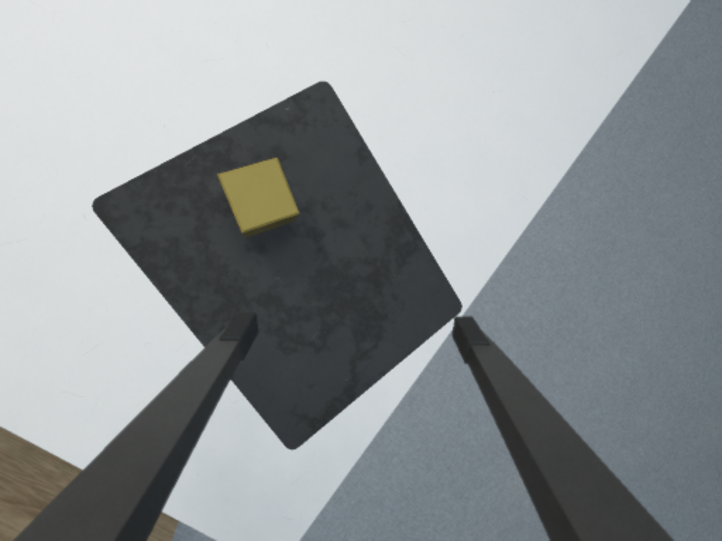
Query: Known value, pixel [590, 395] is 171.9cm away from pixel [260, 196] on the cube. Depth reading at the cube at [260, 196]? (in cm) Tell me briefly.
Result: 23cm from the camera.
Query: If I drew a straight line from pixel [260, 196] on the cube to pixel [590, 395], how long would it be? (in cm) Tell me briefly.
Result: The stated value is 171.9cm.
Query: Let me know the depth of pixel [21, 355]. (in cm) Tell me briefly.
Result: 22.7cm.
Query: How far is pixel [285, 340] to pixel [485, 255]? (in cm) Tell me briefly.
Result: It comes to 23.4cm.
